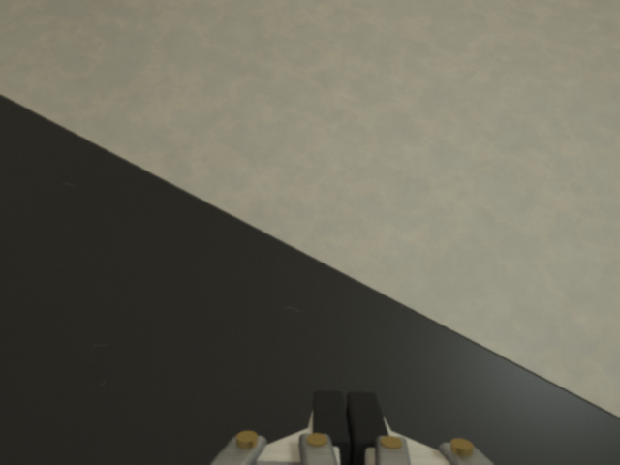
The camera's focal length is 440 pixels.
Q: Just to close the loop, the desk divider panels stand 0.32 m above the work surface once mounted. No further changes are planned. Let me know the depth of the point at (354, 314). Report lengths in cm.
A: about 22.7 cm
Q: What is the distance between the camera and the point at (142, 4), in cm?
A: about 142.8 cm
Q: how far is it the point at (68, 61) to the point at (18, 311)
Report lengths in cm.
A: about 130.6 cm
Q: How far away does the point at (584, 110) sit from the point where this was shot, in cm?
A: about 126.9 cm
